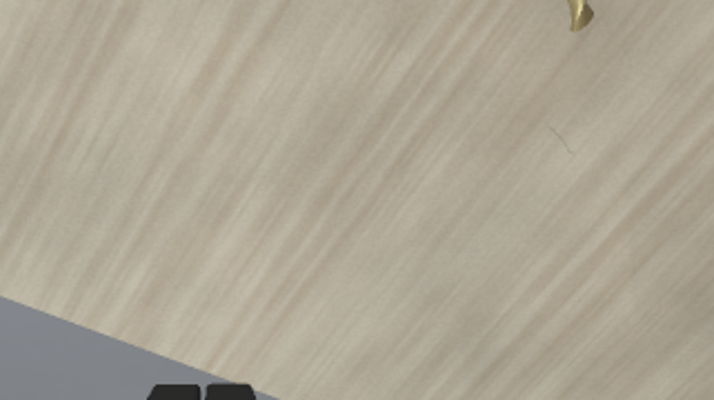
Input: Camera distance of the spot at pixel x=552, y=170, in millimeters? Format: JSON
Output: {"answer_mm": 250}
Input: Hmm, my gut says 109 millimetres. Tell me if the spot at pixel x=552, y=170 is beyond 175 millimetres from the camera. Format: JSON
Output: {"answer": true}
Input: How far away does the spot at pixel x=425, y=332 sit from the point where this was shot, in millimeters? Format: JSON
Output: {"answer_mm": 278}
